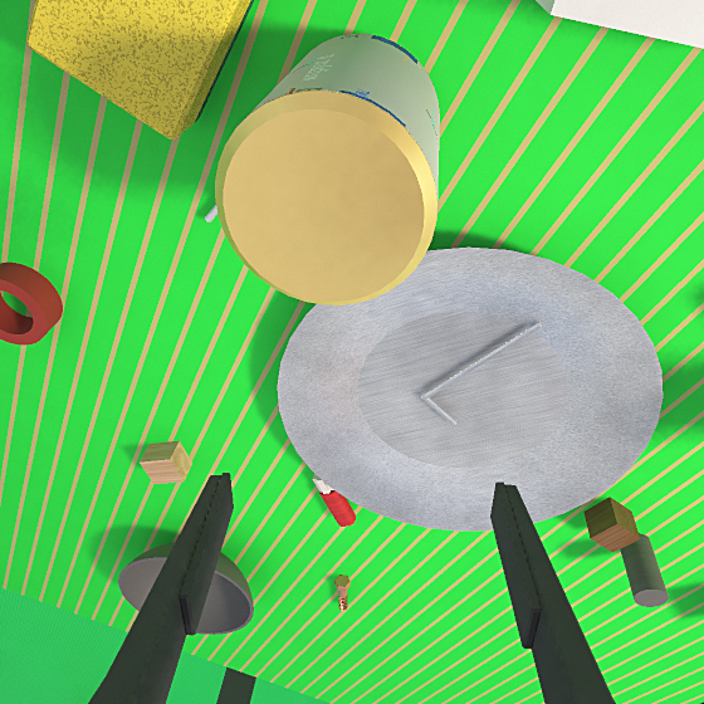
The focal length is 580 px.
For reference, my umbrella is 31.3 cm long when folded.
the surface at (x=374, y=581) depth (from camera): 50.9 cm
